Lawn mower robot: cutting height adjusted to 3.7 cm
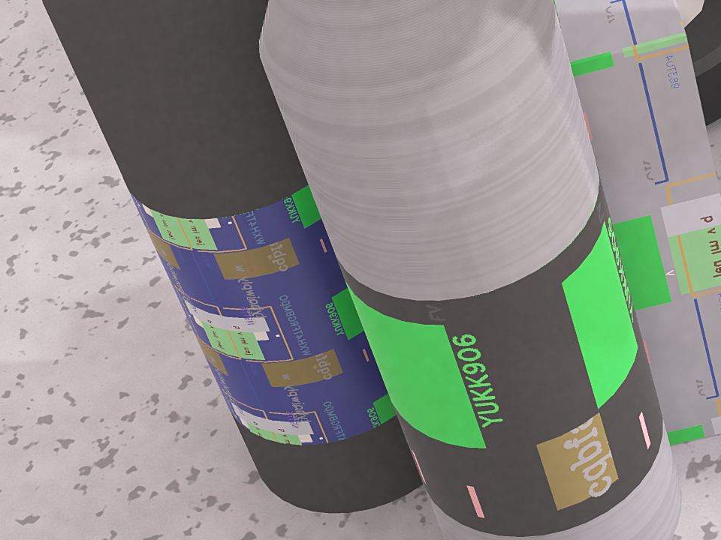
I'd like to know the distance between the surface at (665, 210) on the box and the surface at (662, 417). Approximately 10 cm.
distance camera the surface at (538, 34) Approximately 60.8 cm.
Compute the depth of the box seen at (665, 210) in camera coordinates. Approximately 71 cm.
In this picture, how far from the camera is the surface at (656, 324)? Approximately 74.4 cm.
